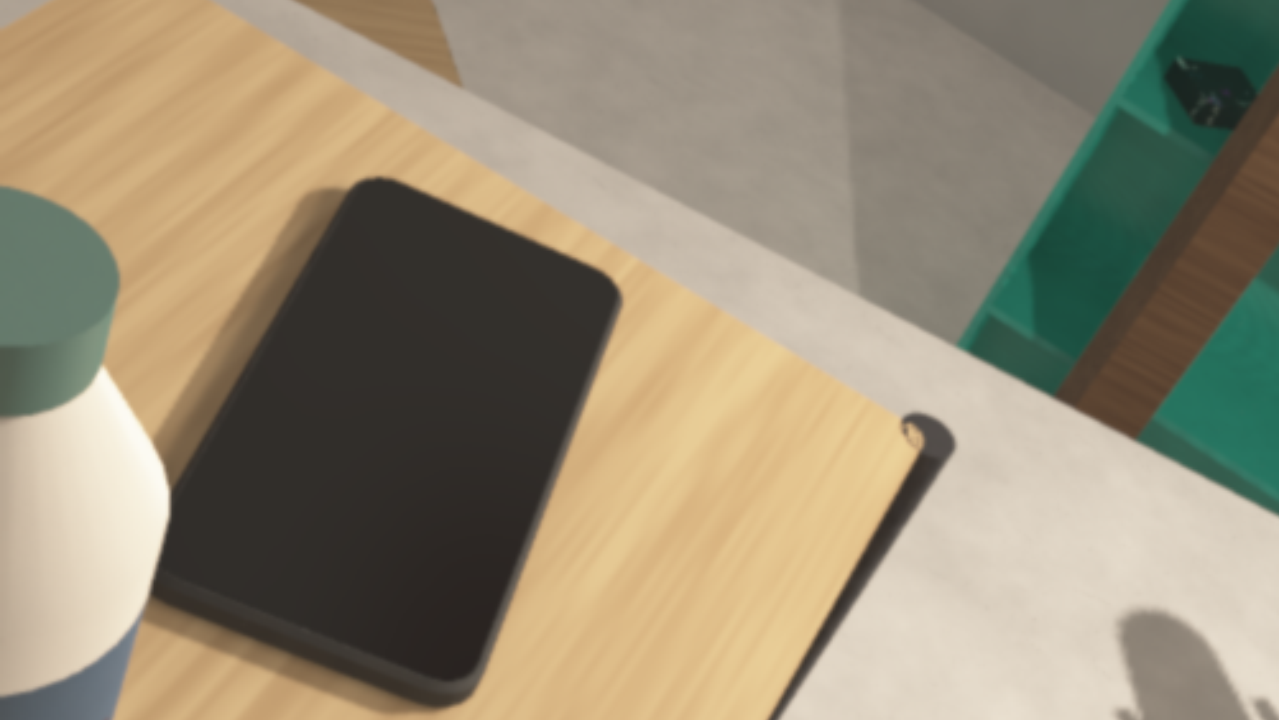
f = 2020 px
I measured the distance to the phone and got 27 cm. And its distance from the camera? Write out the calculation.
Depth ≈ 27.0 cm (given)
So the depth is 27.0 cm.
